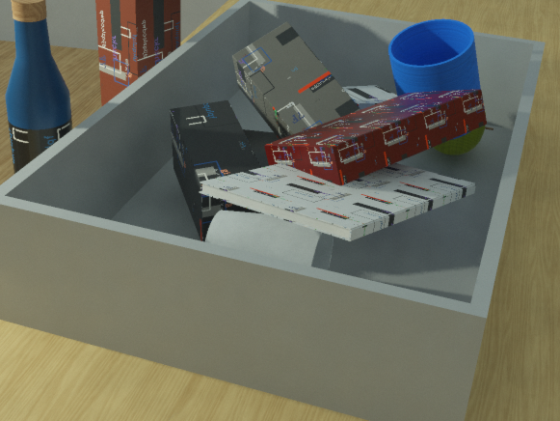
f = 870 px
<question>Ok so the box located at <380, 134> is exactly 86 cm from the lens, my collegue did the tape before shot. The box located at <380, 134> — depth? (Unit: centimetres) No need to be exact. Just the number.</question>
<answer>86</answer>
